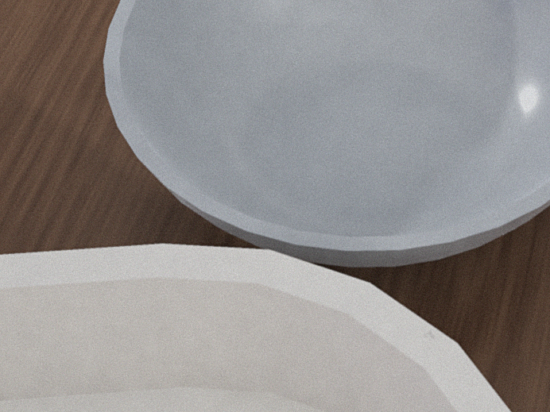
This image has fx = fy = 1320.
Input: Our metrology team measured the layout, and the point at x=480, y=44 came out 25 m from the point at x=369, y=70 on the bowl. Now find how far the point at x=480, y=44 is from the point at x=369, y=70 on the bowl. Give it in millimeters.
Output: That 25 m doesn't fit this picture. I'd estimate 25mm.
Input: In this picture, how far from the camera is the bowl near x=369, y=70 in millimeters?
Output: 286mm
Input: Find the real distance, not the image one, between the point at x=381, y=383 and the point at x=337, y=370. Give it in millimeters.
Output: 10mm
